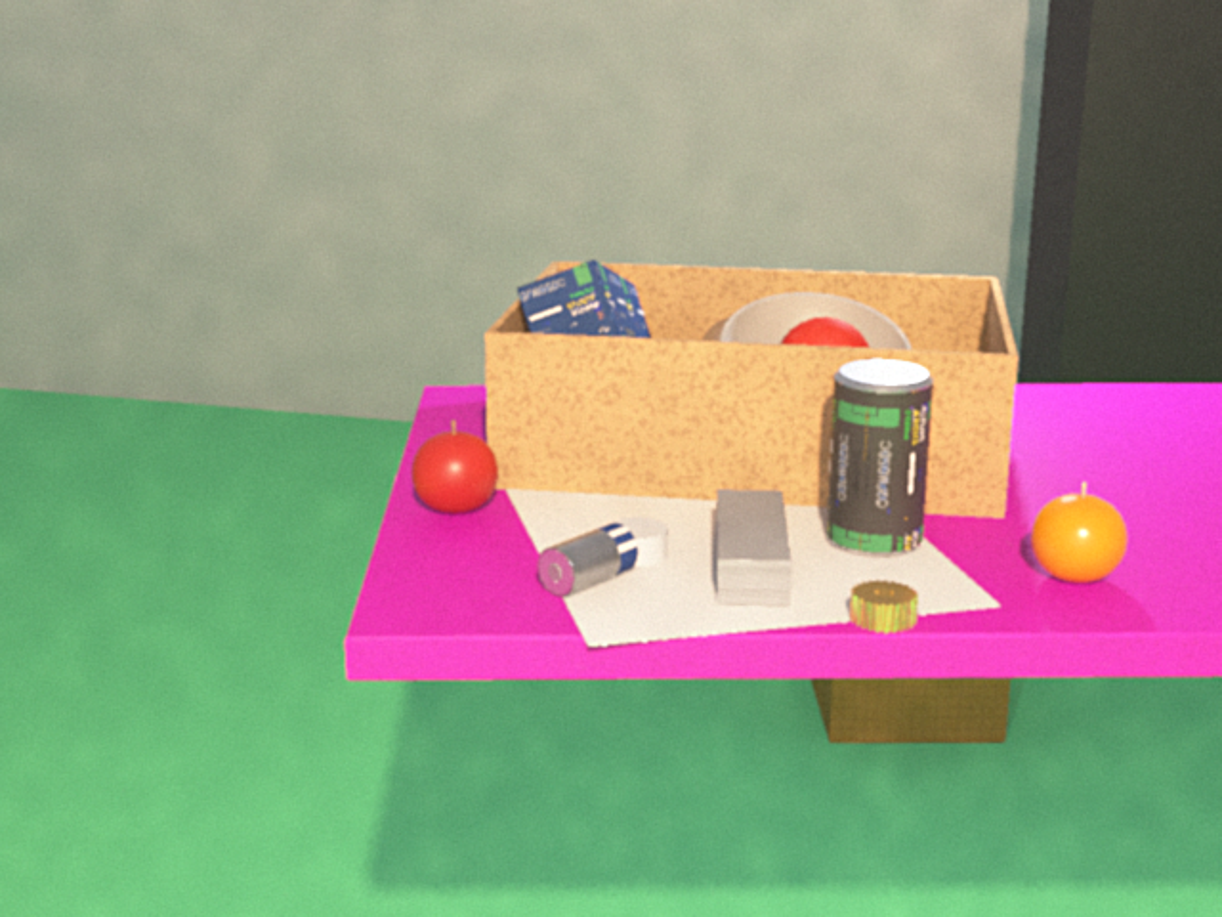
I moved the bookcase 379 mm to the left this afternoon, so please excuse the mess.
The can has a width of 63 mm.
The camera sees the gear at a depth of 1021 mm.
